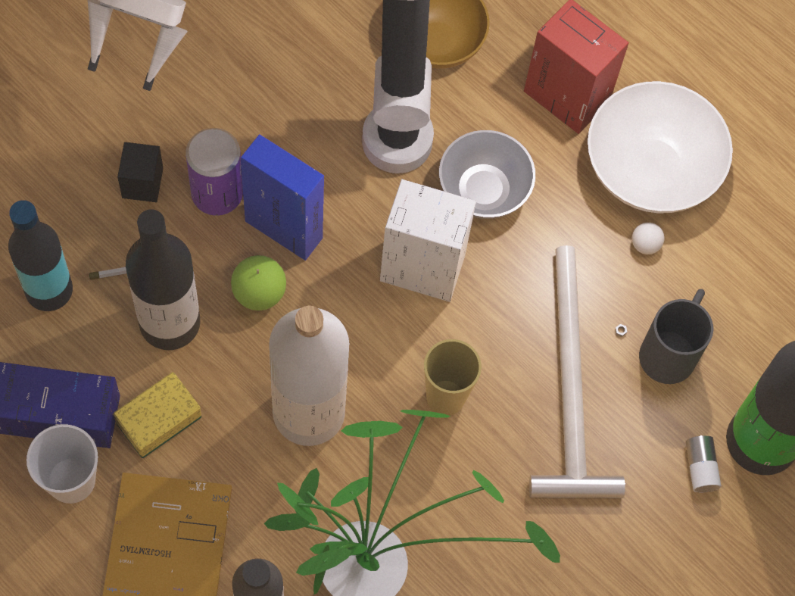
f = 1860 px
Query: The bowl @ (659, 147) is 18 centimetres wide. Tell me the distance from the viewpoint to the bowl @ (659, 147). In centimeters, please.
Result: 241 centimetres
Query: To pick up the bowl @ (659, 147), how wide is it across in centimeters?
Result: 18 centimetres
